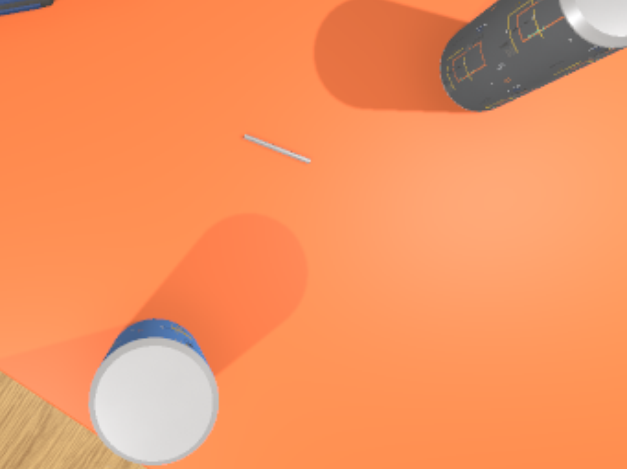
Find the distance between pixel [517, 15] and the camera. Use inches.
The camera is 14.2 in from pixel [517, 15].
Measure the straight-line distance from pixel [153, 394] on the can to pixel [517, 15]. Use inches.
Around 12.3 in, point to point.
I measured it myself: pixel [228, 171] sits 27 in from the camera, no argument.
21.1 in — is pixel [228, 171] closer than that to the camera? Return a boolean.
false
